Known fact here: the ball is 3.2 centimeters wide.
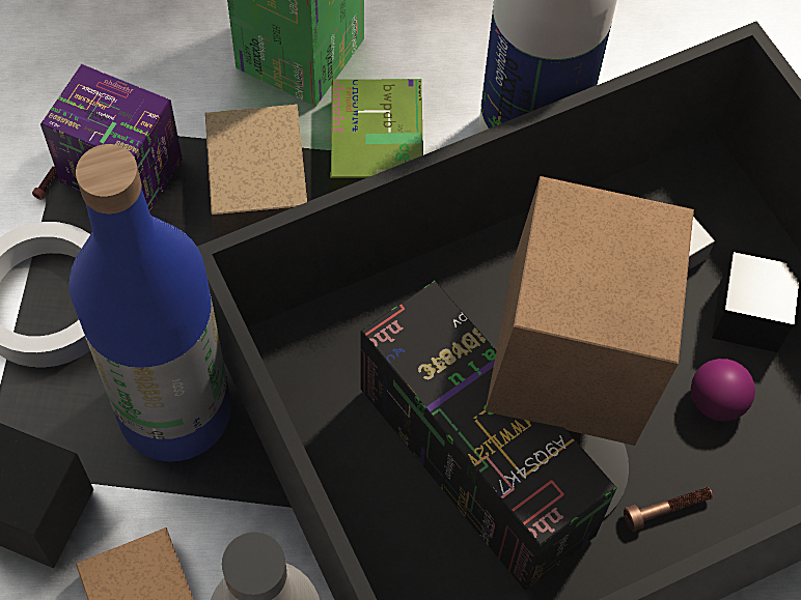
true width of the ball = 3.2 centimeters
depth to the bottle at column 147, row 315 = 66.4 centimeters
